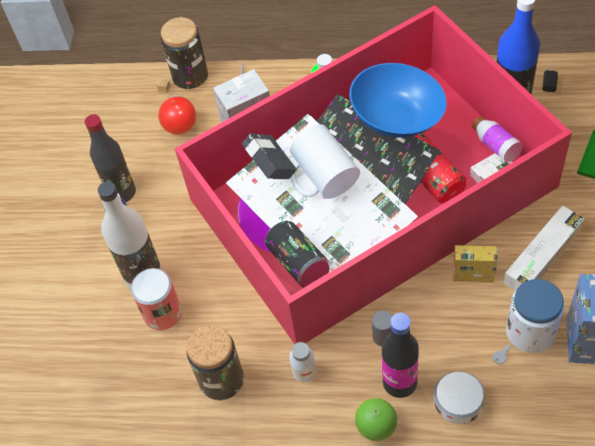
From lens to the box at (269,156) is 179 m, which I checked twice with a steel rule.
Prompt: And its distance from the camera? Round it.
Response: 179 m can't be right. It looks like about 179 centimetres.

